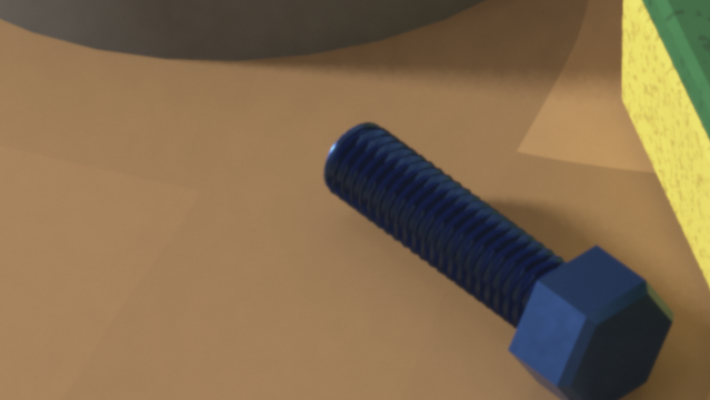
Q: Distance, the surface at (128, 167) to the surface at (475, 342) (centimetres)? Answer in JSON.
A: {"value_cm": 5.2}
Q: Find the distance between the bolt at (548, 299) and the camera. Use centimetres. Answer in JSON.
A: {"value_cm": 52.8}
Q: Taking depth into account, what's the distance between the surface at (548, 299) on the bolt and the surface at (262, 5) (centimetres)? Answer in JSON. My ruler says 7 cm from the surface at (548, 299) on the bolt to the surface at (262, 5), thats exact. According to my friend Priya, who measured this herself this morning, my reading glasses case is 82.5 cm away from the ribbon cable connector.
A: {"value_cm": 7}
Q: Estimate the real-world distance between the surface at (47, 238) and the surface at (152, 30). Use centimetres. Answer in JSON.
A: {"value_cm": 3.6}
